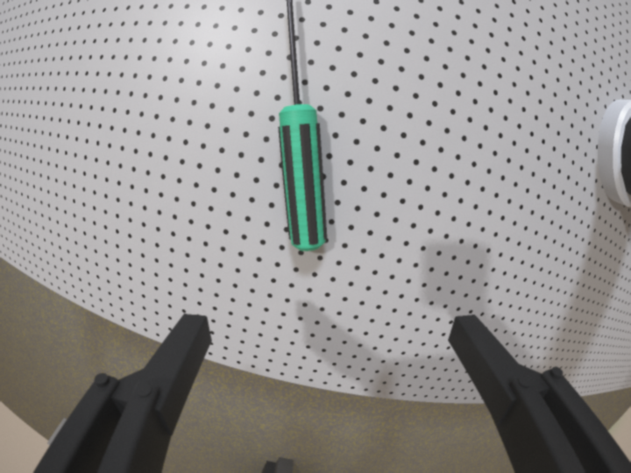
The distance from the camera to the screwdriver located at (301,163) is 13.8 centimetres.
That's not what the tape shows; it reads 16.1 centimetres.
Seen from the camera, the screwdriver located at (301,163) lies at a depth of 16.1 centimetres.
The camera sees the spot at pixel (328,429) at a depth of 145.8 centimetres.
